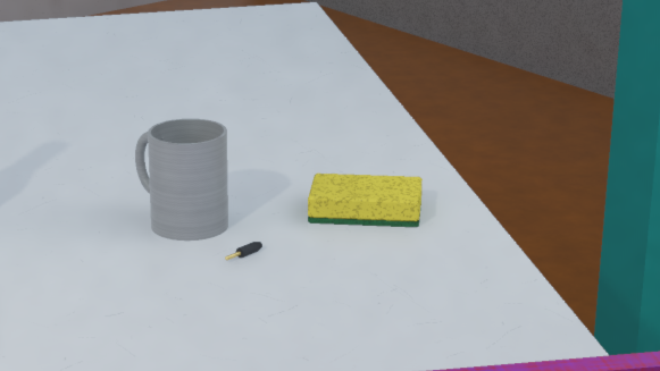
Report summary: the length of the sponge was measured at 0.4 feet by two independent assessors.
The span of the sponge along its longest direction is 0.4 feet.
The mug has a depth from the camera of 5.6 feet.
